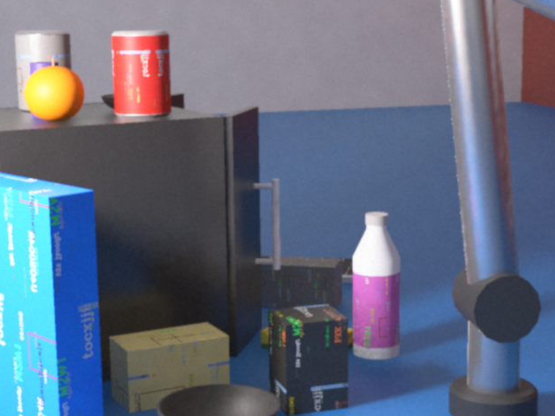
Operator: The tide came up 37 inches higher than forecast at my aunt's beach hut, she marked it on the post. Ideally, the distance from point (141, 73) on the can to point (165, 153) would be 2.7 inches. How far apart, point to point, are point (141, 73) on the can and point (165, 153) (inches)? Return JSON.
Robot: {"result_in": 4.2}
